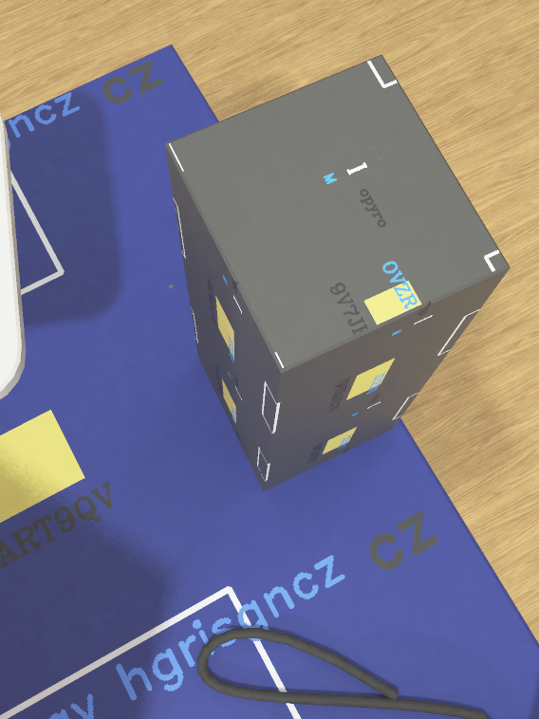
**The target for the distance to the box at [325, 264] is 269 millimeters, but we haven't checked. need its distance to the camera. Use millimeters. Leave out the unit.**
235

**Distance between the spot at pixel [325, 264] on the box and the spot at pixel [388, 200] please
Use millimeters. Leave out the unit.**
25

